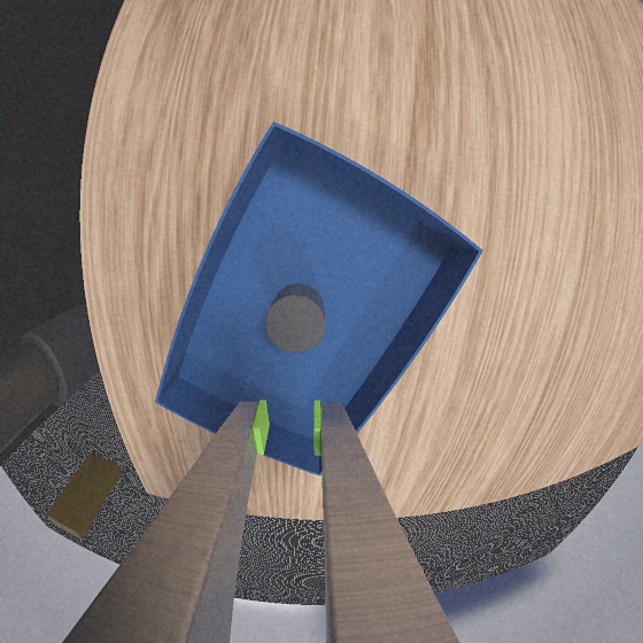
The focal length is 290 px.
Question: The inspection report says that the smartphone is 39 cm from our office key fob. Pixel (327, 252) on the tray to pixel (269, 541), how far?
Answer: 249.6 cm

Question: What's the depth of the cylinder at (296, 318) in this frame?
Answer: 17 cm

